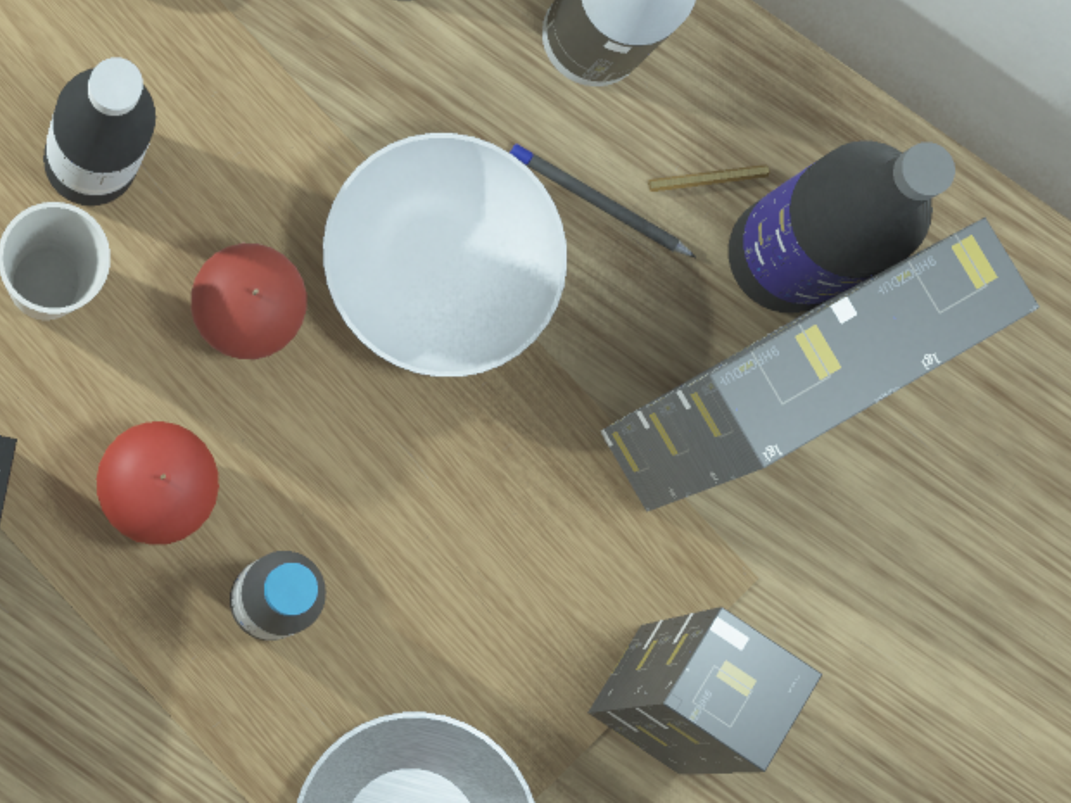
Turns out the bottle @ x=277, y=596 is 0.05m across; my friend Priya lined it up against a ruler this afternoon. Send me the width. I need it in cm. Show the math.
Actual size ~ 5.0 cm (as stated)
There's nothing to calculate: the width is 5.0 cm.
